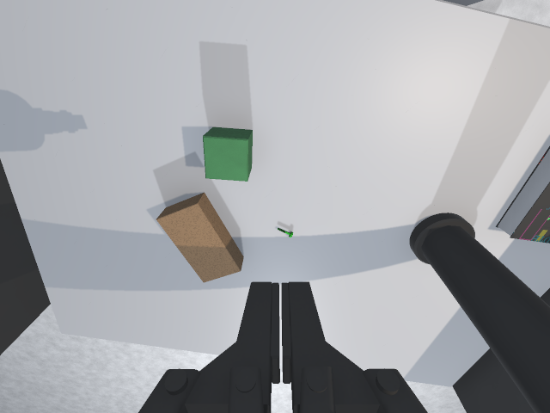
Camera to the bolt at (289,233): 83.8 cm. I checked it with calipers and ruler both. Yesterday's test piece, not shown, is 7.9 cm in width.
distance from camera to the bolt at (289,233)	83.8 cm
